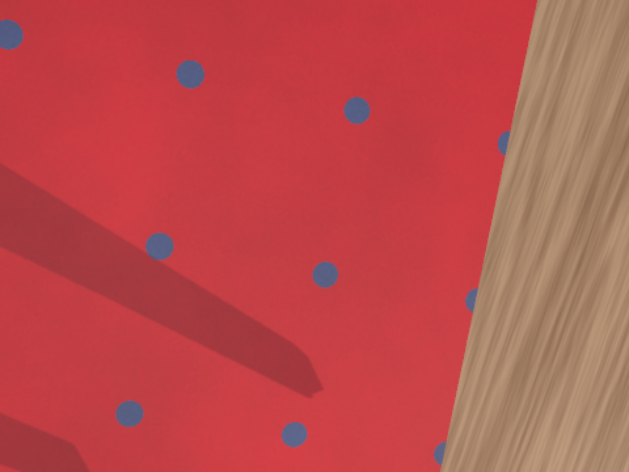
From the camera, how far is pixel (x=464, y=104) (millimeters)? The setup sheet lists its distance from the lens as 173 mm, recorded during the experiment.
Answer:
173 mm.
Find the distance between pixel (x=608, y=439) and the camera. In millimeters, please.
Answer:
192 mm.
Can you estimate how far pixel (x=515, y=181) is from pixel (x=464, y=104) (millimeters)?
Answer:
25 mm.
